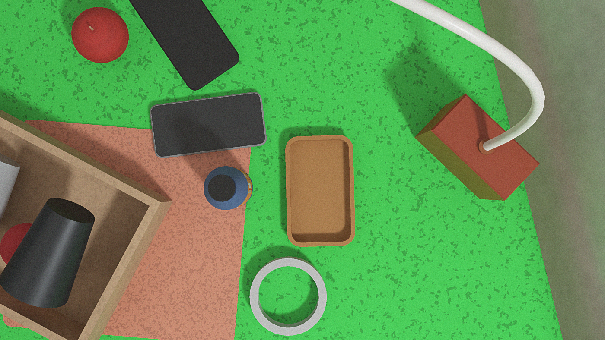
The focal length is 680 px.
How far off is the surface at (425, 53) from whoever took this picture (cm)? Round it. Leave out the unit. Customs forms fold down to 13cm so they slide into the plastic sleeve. 87
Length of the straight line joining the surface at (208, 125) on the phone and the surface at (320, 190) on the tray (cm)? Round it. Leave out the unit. 16
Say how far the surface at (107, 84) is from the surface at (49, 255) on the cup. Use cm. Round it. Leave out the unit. 24
